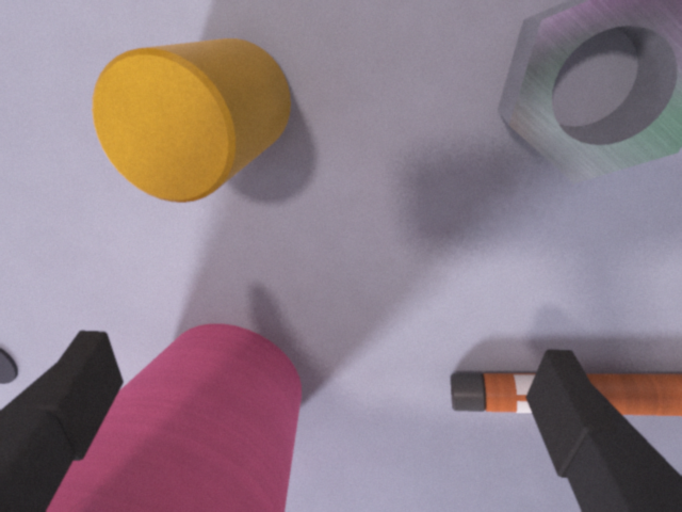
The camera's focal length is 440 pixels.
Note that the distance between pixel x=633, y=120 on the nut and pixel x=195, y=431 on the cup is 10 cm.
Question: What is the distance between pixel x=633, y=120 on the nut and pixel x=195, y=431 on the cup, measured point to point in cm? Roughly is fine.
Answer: 10

